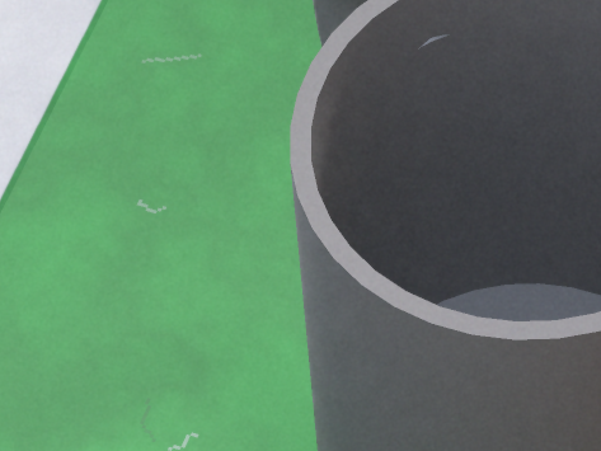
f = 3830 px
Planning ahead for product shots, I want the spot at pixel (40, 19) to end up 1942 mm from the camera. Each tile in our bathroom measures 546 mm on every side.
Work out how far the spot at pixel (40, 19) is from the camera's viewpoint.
Maybe 1764 mm.
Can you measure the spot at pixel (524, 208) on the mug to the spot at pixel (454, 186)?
My estimate is 15 mm.
